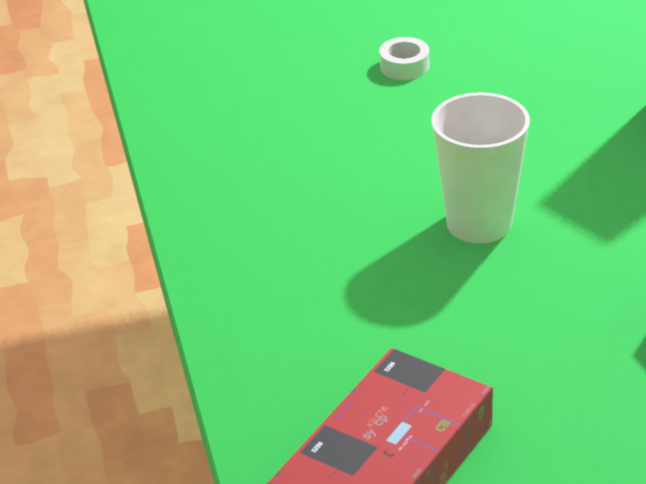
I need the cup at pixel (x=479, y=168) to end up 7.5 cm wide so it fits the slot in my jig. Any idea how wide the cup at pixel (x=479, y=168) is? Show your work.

Depth ≈ 130.0 cm
Endpoints: (440, 173), (522, 161)
Size in the image = sqrt((522 - 440)^2 + (173 - 161)^2) = 83 px
Focal length ≈ 1590 px
Real size = depth * size in the image / focal length = 130.0 * 83 / 1590 = 6.8 cm
